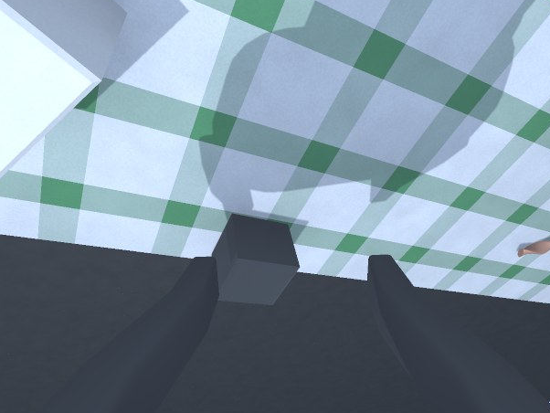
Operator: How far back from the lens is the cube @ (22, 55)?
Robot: 6.9 centimetres
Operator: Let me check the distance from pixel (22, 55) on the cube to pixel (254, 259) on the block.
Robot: 10.7 centimetres
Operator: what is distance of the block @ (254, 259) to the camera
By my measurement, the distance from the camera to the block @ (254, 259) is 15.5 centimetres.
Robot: 15.5 centimetres
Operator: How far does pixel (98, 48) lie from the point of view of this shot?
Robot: 8.2 centimetres
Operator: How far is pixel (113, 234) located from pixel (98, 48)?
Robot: 10.4 centimetres
